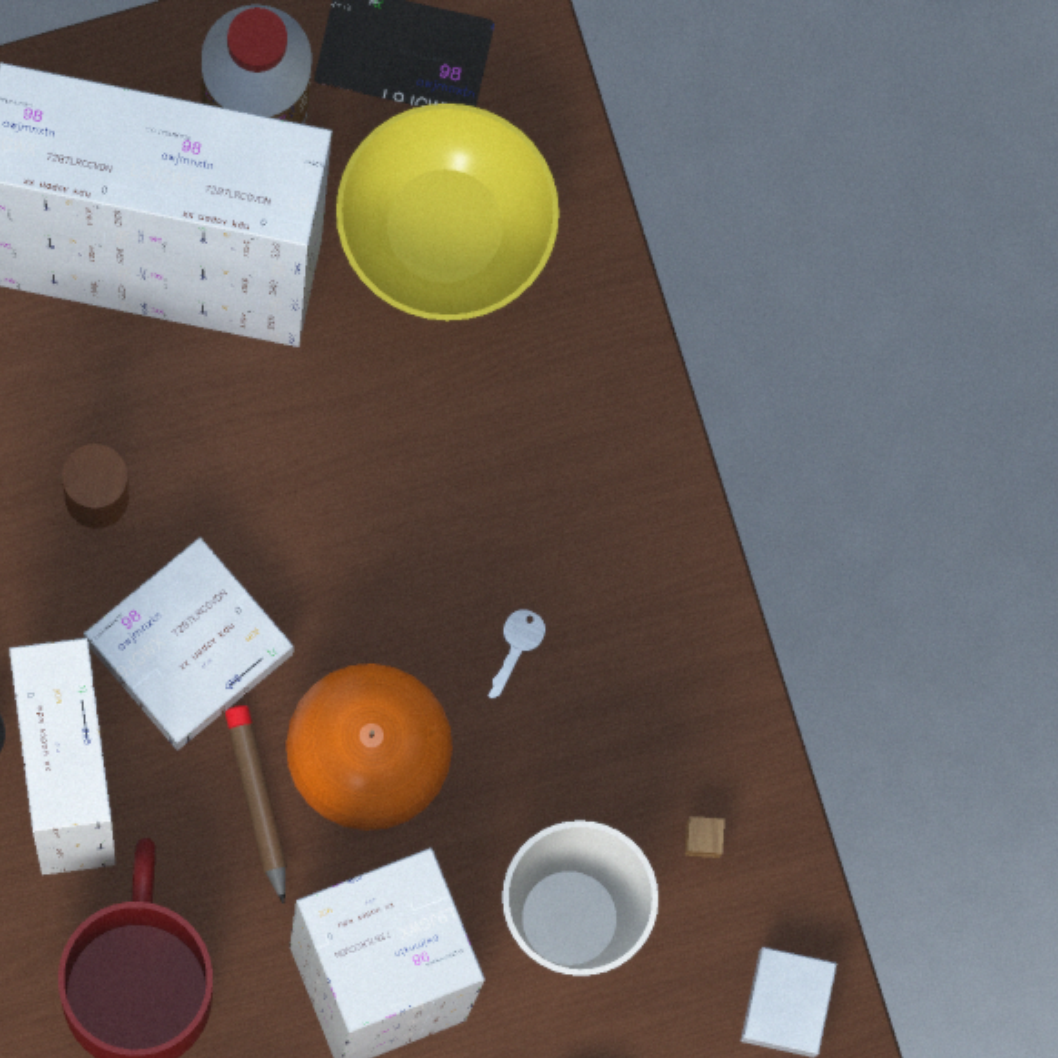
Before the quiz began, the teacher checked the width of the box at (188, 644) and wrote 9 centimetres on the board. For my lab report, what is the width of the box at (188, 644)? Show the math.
Physical size ~ 9.0 cm (from the question)
So the width is 9.0 cm.
